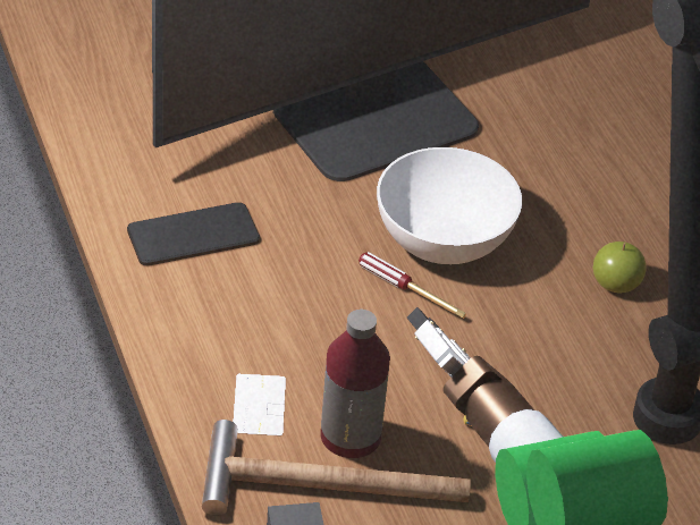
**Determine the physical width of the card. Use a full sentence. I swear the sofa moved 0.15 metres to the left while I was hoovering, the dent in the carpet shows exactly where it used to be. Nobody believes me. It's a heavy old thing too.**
The card measures 0.05 metres across.

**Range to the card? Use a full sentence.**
The card has a depth from the camera of 2.3 metres.

